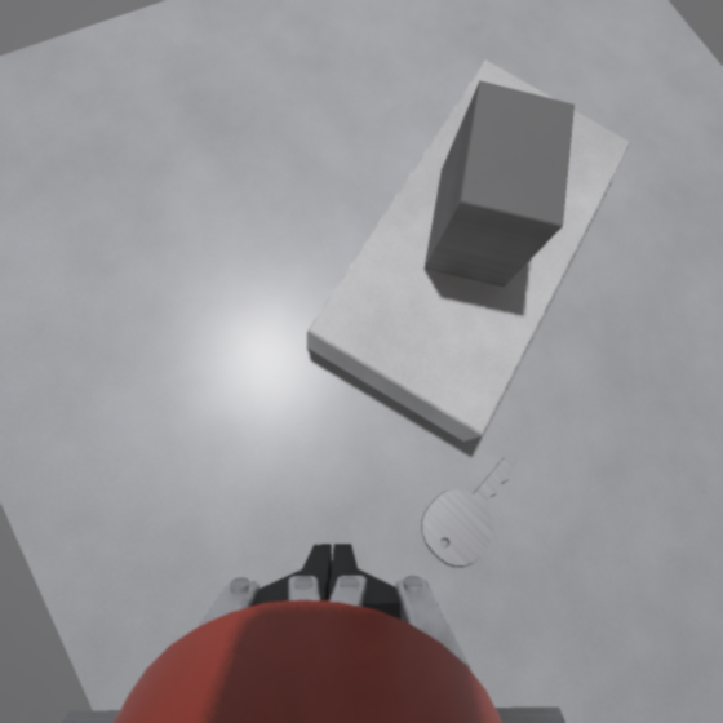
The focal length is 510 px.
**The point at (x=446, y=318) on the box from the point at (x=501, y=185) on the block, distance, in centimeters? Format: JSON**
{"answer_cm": 5.7}

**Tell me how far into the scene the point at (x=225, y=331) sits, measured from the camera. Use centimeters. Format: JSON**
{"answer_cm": 21.4}

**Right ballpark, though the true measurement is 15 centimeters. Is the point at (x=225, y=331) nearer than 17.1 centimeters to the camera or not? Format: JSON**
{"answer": true}

